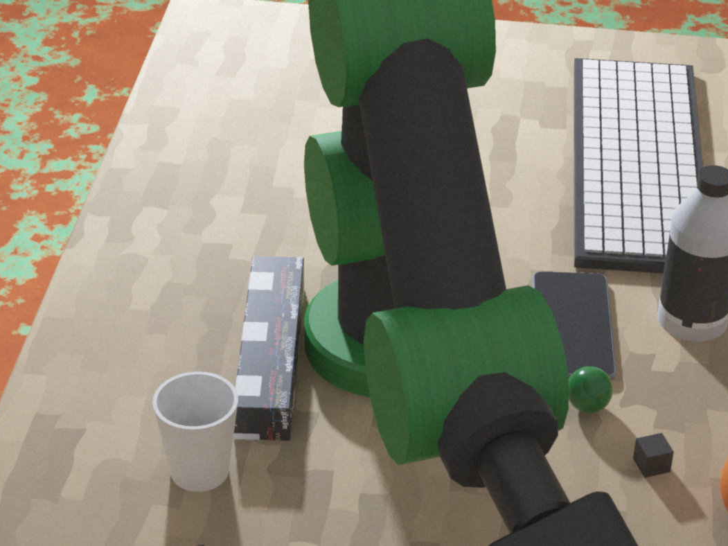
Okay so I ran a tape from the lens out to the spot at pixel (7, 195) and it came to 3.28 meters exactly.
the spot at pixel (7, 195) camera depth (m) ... 3.28
